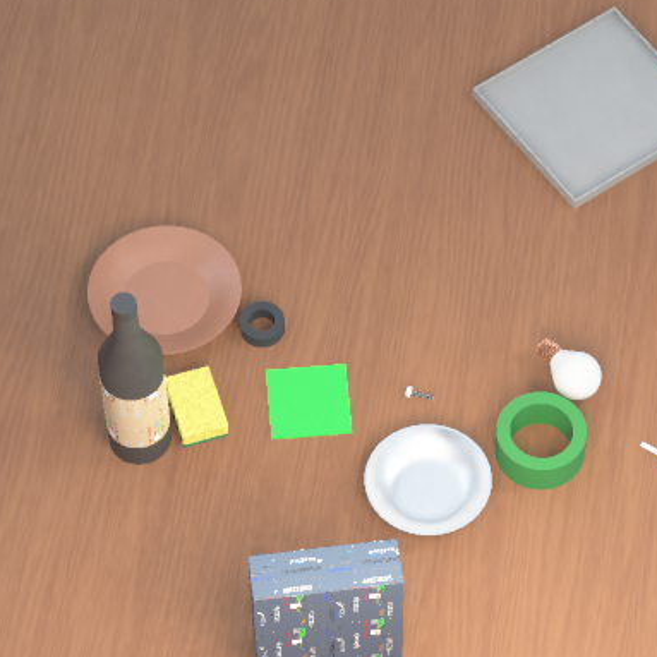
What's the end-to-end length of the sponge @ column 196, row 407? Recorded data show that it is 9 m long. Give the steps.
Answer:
9 m can't be right, so I'll go by the picture.
Distance from the camera ~ 374.3 cm
Edges: (186, 373), (207, 442)
Size in pixels = sqrt((207 - 186)**2 + (442 - 373)**2) = 72 px
Focal length ~ 3080 px
True size = distance from the camera * size in pixels / focal length = 374.3 * 72 / 3080 = 8.7 cm
